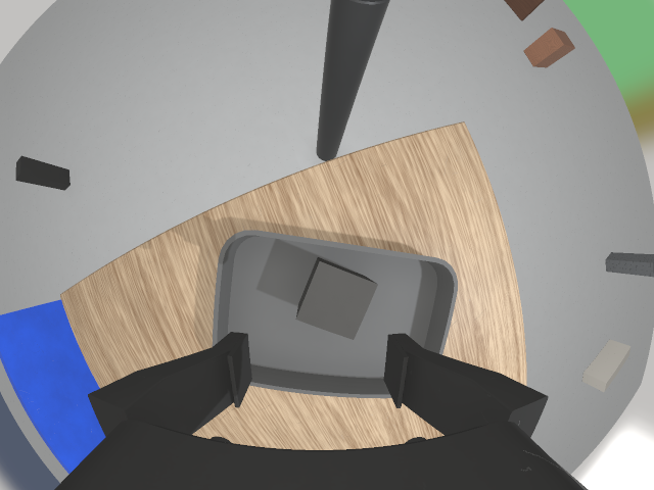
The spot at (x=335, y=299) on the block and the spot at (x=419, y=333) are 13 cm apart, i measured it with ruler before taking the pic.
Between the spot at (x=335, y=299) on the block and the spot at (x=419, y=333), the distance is 13 cm.
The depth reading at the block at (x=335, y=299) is 21 cm.
